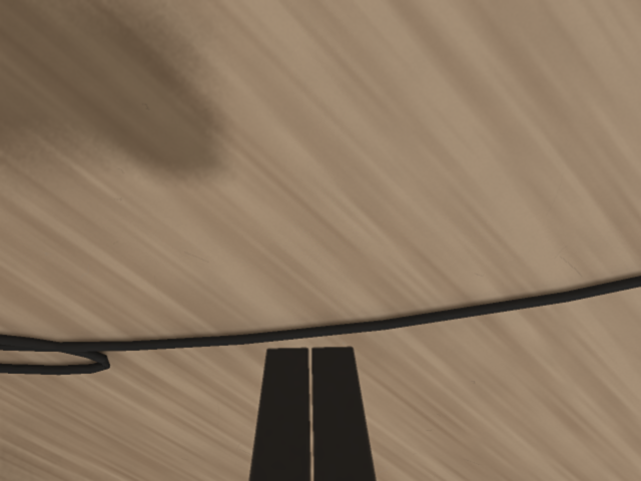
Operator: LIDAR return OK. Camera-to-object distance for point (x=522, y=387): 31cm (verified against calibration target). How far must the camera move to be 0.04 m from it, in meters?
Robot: 0.27 m.
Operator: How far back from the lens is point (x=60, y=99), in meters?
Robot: 0.219 m.
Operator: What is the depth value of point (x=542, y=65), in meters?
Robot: 0.209 m.
